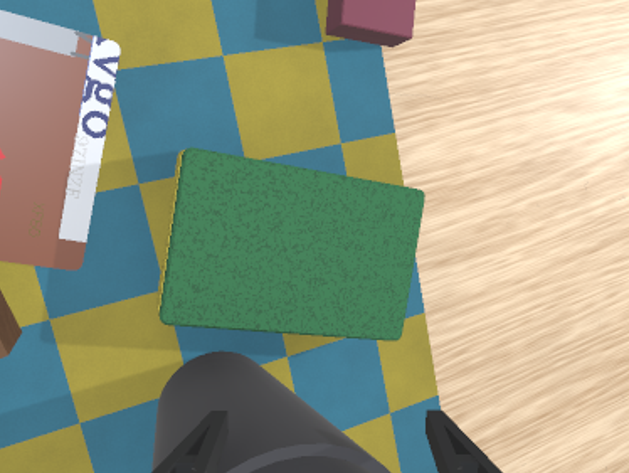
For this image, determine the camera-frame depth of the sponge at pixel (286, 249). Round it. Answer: 21 cm.
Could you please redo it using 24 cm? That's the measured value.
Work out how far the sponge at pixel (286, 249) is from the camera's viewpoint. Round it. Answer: 24 cm.
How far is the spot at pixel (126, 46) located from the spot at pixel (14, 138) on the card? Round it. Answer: 6 cm.
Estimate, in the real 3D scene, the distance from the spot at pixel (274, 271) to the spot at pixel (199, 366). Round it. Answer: 5 cm.
